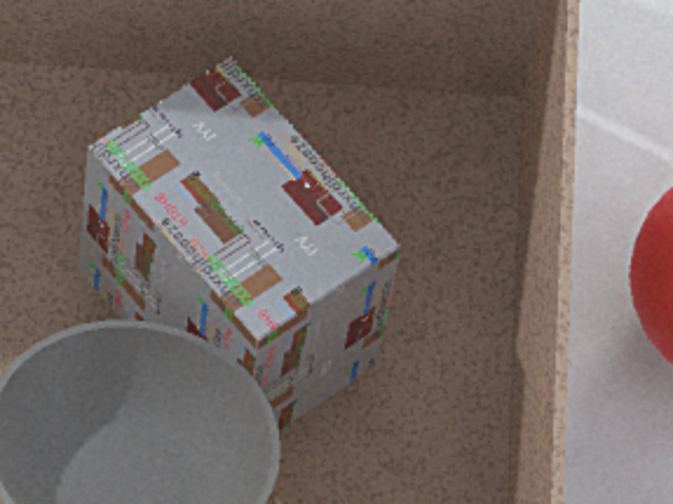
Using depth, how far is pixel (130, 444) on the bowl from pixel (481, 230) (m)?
0.2 m
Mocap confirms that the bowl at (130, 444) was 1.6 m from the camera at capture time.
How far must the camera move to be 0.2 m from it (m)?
1.4 m
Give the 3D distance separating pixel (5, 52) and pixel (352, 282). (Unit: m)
0.2 m
